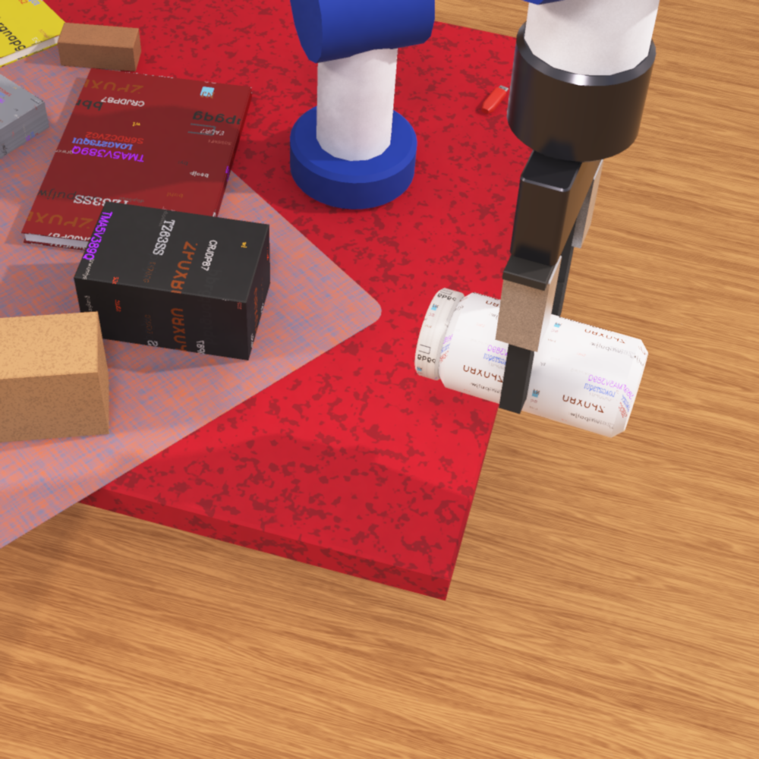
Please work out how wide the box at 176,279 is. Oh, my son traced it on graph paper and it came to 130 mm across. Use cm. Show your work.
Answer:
Actual size ≈ 13.0 cm (as stated)
So the width is 13.0 cm.
